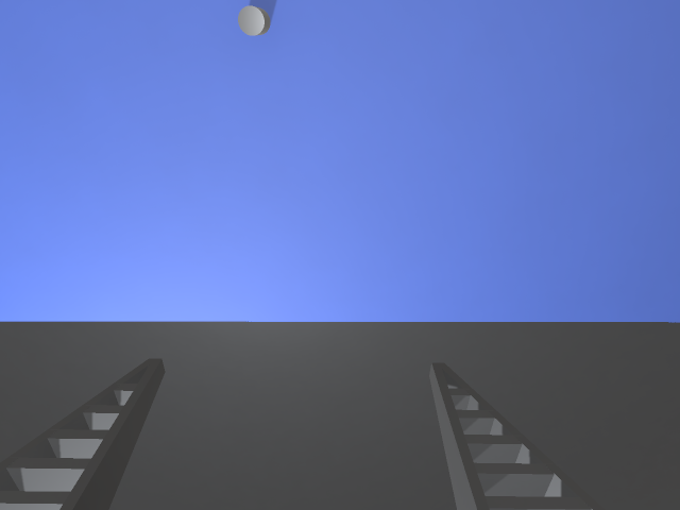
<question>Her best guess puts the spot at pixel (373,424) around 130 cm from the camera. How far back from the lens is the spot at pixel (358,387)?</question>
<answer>Along the camera's viewing axis, the spot at pixel (358,387) is 140 cm out.</answer>
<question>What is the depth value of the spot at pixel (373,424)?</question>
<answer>The distance from the camera to the spot at pixel (373,424) is 149 cm.</answer>
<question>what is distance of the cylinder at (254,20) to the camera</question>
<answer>Seen from the camera, the cylinder at (254,20) lies at a depth of 32 cm.</answer>
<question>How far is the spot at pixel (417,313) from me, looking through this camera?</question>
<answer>In camera coordinates, the spot at pixel (417,313) has a depth of 49 cm.</answer>
